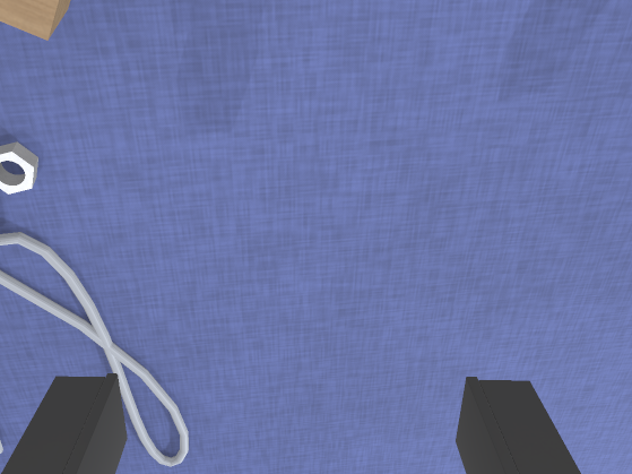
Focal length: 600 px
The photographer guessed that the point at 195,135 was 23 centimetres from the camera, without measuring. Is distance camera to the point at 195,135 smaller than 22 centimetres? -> Yes
